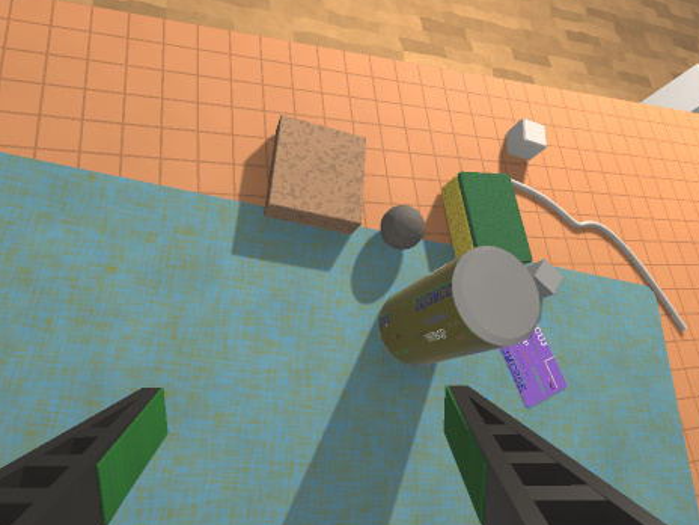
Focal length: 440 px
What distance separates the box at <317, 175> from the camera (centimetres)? The depth is 37.8 centimeters.
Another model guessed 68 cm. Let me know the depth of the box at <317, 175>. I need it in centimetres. Looks like 37.8 centimeters.
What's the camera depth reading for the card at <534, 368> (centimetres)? It's 42.3 centimeters away.
